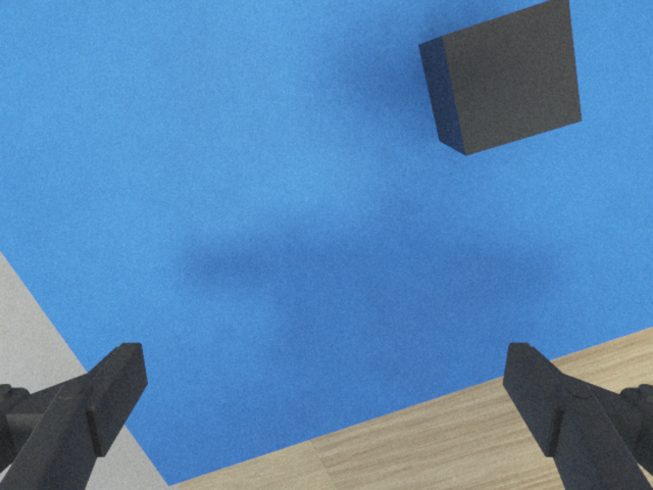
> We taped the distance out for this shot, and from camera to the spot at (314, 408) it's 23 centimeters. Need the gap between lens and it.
23 centimeters
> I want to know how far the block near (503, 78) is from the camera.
14 centimeters
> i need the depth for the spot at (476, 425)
23 centimeters
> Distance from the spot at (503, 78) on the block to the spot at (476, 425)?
18 centimeters
